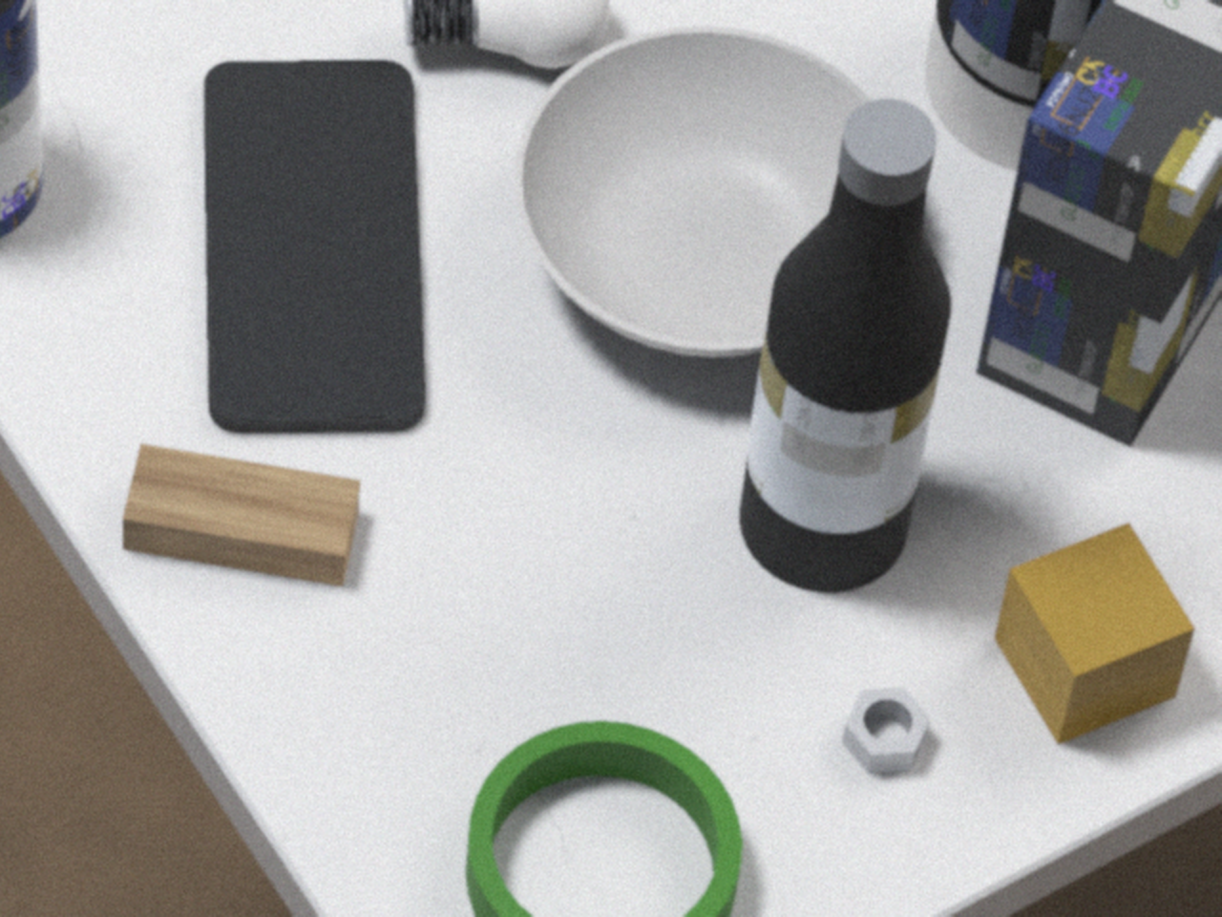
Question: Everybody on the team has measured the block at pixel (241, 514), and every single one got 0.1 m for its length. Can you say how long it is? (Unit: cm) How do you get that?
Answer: Real size = 10.0 cm (as stated)
Answer: 10.0 cm
